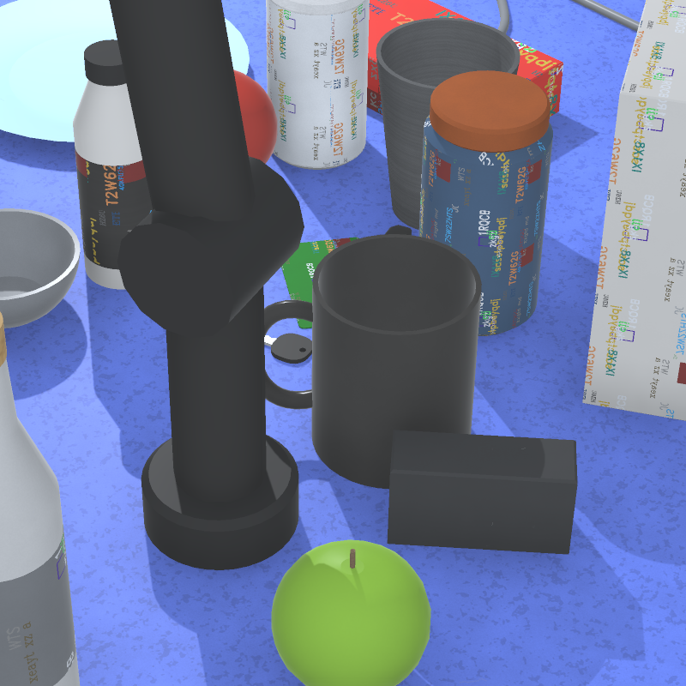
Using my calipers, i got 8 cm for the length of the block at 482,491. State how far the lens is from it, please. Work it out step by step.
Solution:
True size = 8.0 cm (given)
Edge pixels: (389, 486), (575, 497)
Size in pixels = sqrt((575 - 389)^2 + (497 - 486)^2) = 186 px
Focal length: about 1920 px
Depth = focal length * true size / size in pixels = 1920 * 8.0 / 186 = 82.6 cm
